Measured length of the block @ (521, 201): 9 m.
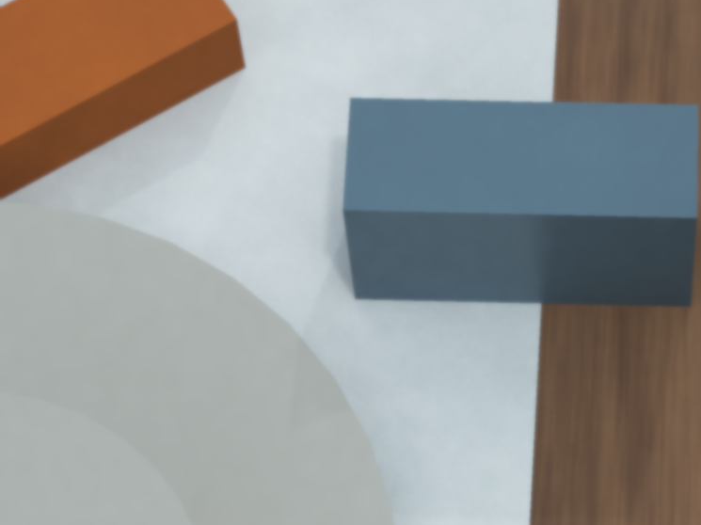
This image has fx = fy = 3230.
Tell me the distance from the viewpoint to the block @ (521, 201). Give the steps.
9 m can't be right, so I'll go by the picture.
True size ≈ 8.7 cm
Edge pixels: (344, 198), (696, 206)
Size in pixels = √((696 - 344)² + (206 - 198)²) = 352 px
Distance from the camera = focal length × true size / size in pixels = 3230 × 8.7 / 352 = 79.8 cm
